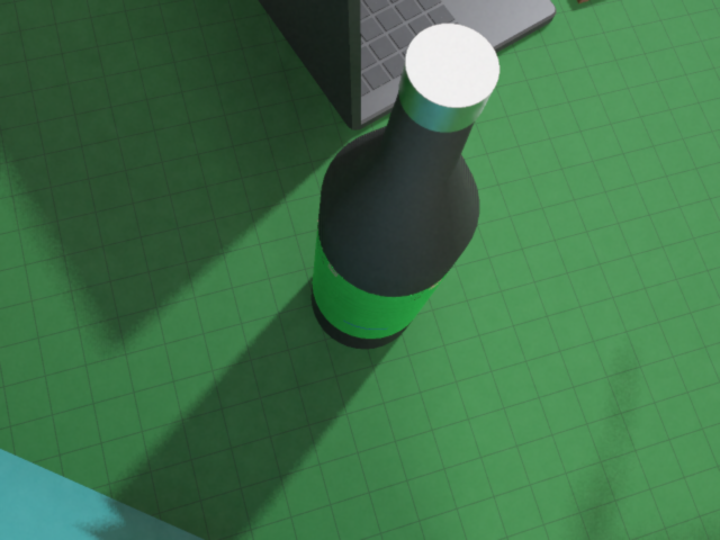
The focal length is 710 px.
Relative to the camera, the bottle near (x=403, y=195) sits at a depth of 287 millimetres.
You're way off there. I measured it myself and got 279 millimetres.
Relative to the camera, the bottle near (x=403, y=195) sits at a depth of 279 millimetres.
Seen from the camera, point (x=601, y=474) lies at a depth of 480 millimetres.
